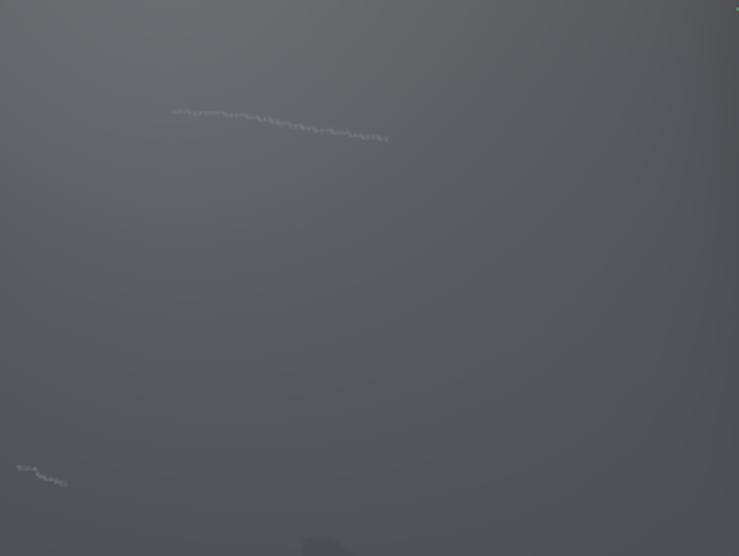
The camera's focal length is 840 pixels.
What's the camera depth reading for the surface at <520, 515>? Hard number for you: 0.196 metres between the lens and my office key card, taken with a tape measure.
Somewhere near 0.151 metres.
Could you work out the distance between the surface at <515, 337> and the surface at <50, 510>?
Roughly 0.098 metres in a straight line.
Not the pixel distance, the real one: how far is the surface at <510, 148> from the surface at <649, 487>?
0.063 metres or so.
